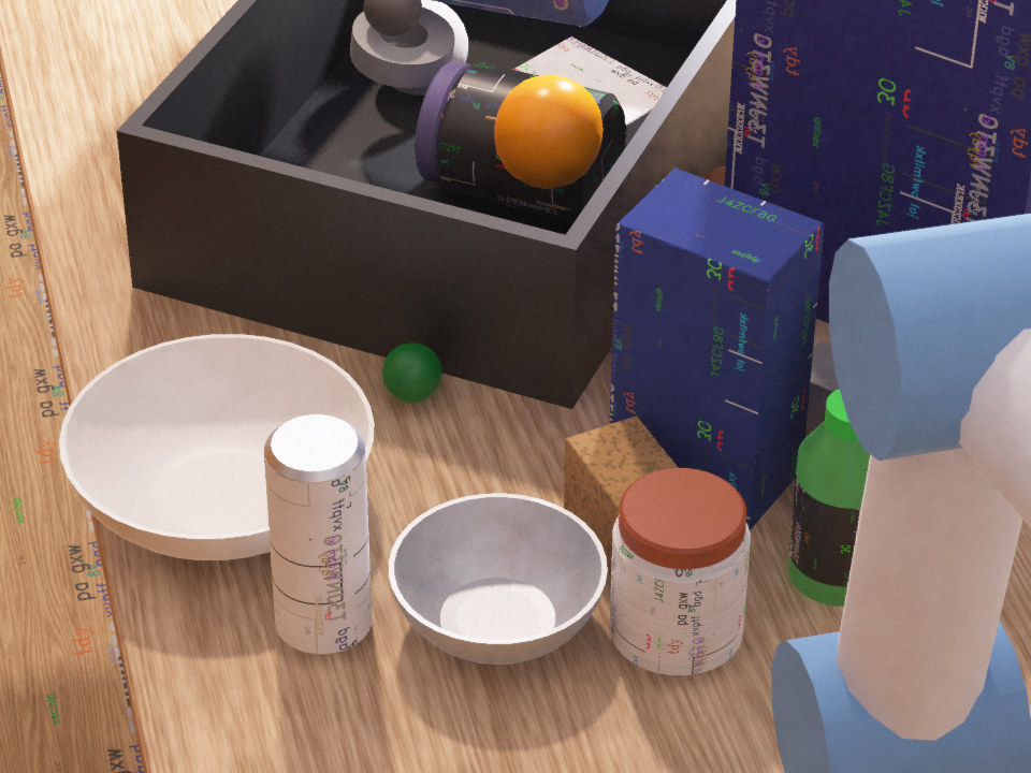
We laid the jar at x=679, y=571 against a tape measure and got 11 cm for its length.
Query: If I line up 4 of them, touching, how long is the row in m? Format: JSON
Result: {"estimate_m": 0.44}
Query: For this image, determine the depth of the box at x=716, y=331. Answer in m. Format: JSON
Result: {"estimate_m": 1.58}
